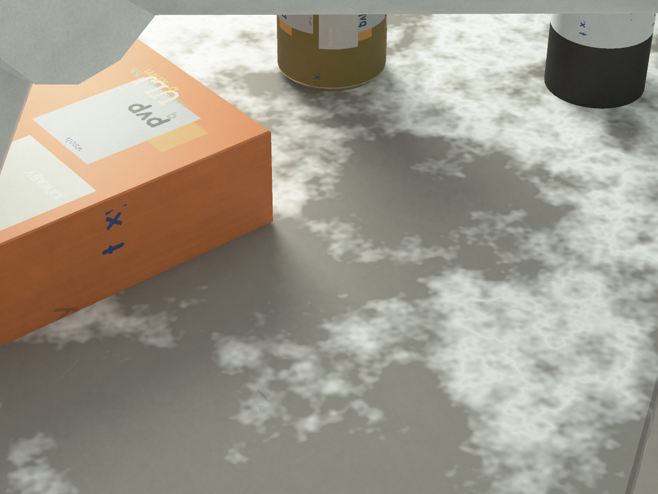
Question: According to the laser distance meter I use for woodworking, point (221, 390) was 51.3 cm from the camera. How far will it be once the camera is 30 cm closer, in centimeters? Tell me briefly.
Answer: It works out to 21.3 cm.

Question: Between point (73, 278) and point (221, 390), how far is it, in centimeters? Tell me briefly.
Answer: As the crow flies, point (221, 390) to point (73, 278) is 7.1 cm.

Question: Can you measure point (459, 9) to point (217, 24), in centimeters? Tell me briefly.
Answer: The 3D distance between point (459, 9) and point (217, 24) comes to 37.6 cm.

